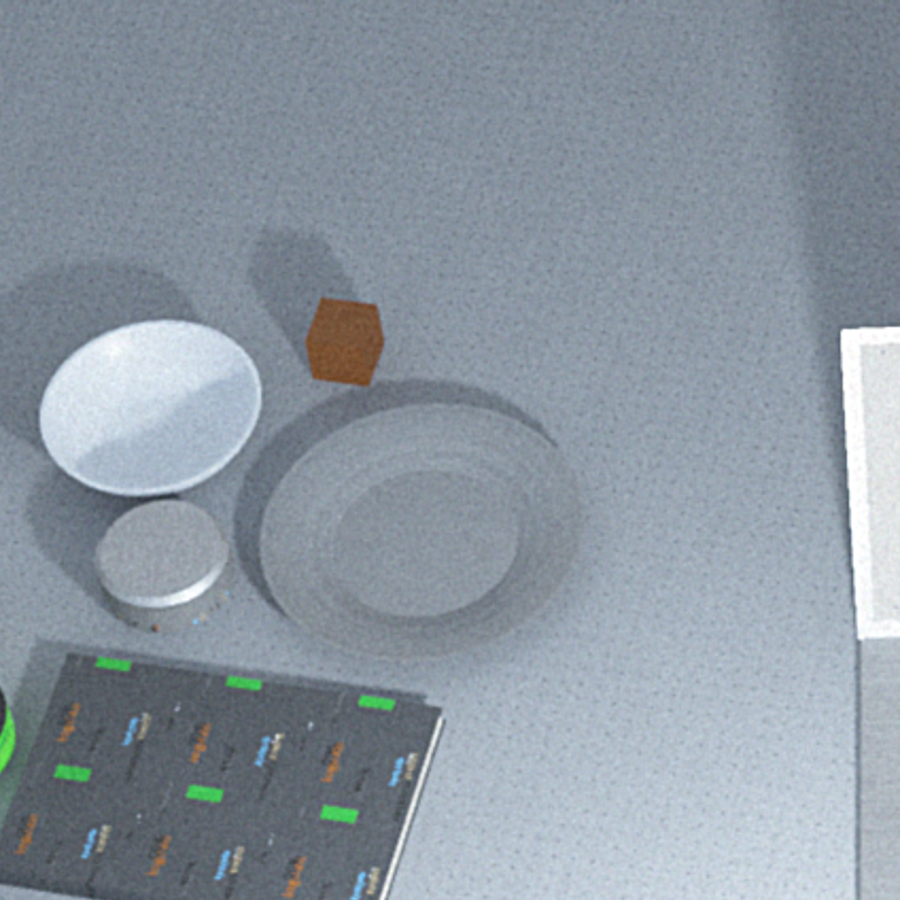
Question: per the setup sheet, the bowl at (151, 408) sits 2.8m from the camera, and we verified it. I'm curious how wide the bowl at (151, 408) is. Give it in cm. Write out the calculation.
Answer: Distance: about 280.0 cm (given)
Endpoints: (41, 408), (257, 408)
Size in pixels = 257 - 41 = 216 px
Focal length: about 5170 px
Actual size = distance * size in pixels / focal length = 280.0 * 216 / 5170 = 11.7 cm
